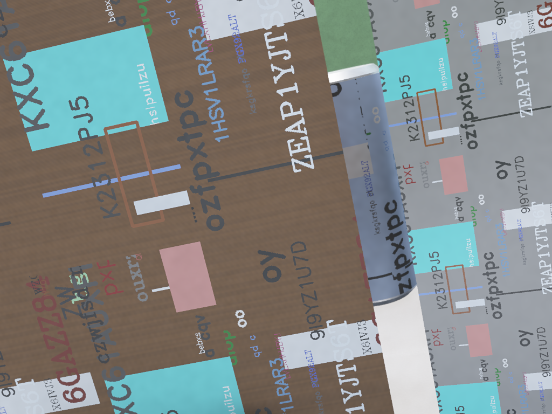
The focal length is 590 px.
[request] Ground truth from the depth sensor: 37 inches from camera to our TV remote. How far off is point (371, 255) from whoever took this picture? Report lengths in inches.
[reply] 13 inches
